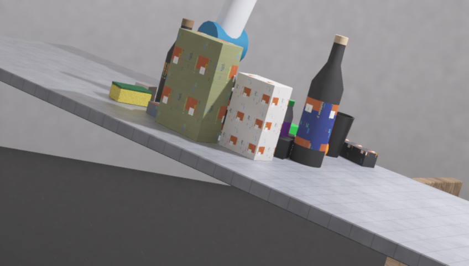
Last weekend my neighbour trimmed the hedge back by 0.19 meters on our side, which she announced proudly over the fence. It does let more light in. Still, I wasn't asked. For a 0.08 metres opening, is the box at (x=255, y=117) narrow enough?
no

